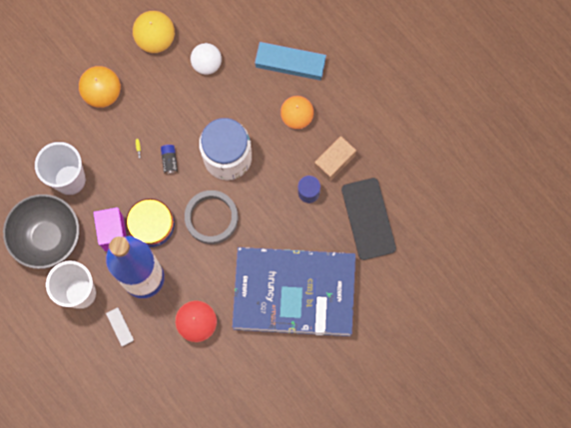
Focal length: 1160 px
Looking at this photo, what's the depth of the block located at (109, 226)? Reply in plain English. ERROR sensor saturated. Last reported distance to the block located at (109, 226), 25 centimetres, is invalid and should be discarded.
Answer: The camera is separated from the block located at (109, 226) by 206 centimetres.
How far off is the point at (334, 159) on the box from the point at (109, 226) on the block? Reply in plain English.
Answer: Measured point to point, the point at (109, 226) on the block and the point at (334, 159) on the box are 42 centimetres apart.
